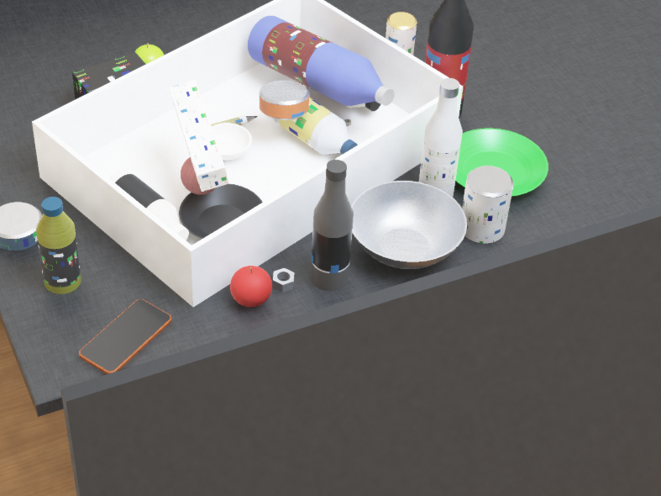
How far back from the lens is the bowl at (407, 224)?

7.2 feet

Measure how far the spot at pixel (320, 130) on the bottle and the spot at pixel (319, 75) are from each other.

0.3 feet

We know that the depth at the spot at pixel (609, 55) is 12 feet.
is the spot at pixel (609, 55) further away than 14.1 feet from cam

No

